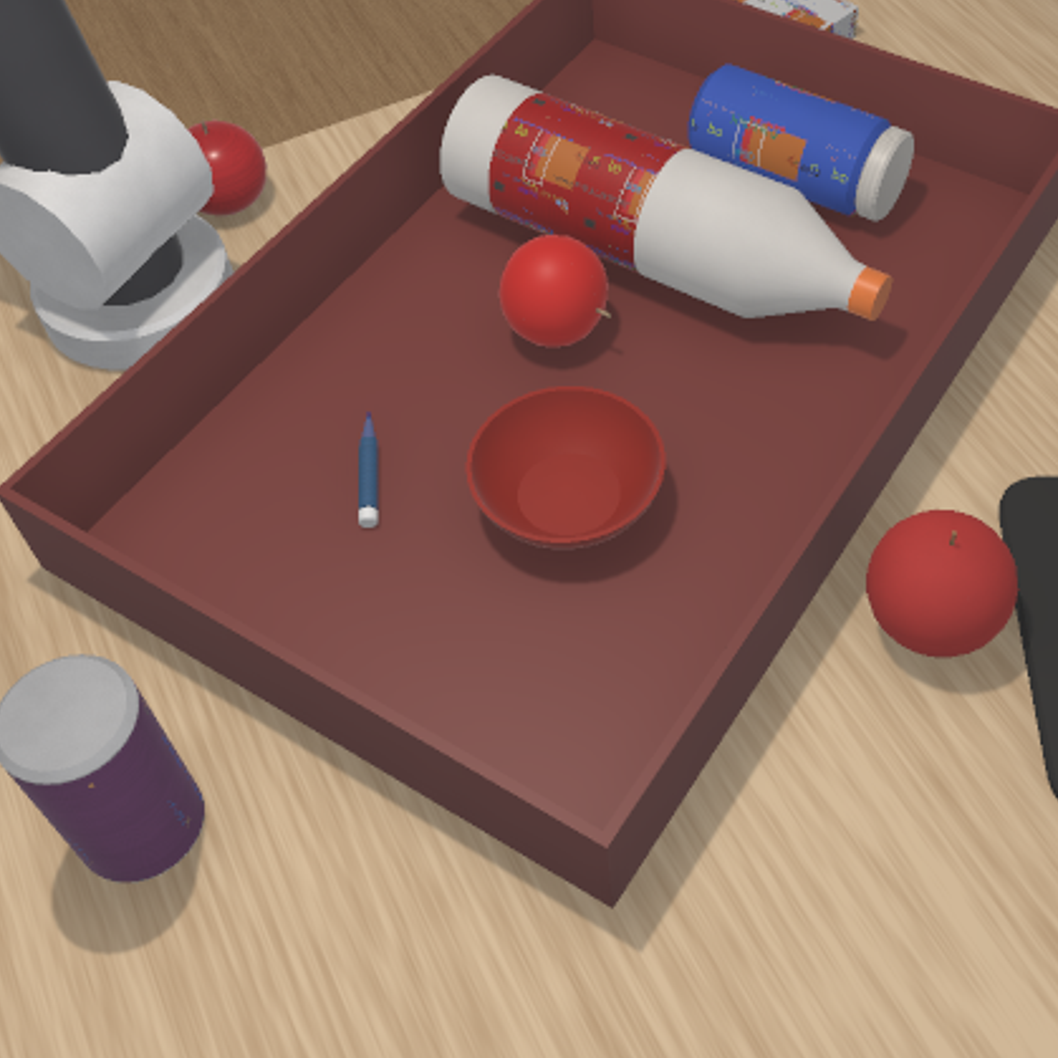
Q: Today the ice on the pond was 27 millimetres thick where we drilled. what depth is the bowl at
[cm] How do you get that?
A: True span ≈ 11.5 cm
Opposite edges: (468, 467), (662, 467)
Apparent span = 662 − 468 = 194 px
Focal length ≈ 1420 px
Distance from the camera = focal length × true span ÷ apparent span = 1420 × 11.5 ÷ 194 = 84.2 cm
